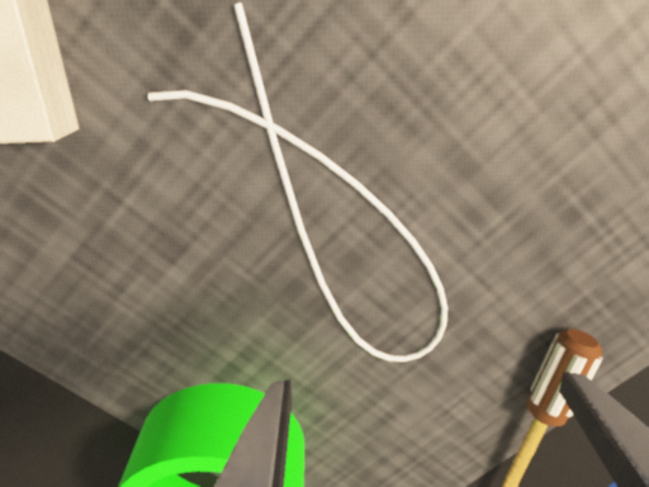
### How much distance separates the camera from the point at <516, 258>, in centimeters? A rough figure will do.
Roughly 23 centimeters.

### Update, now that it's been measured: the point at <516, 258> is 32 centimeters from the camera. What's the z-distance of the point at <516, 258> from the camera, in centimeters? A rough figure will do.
The stated value is 32 centimeters.

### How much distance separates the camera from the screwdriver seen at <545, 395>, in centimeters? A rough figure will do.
Depth: 34 centimeters.

